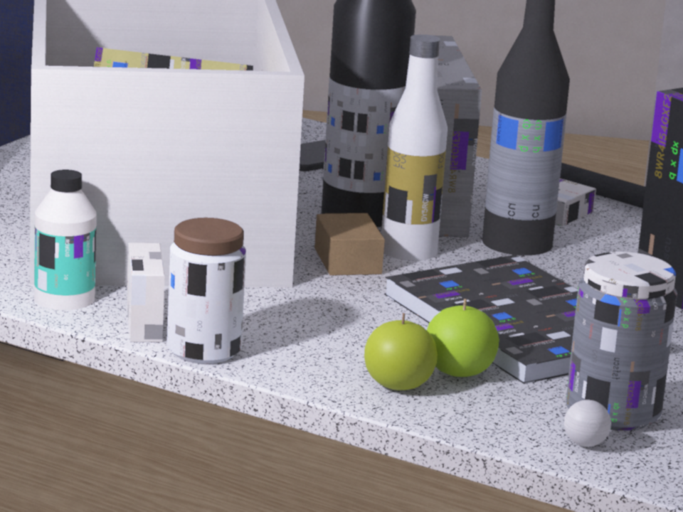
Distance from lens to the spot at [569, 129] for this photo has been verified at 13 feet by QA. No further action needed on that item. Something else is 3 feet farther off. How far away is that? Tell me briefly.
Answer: That comes to 16 feet.
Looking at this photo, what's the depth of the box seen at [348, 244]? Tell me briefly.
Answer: 5.5 feet from the camera.
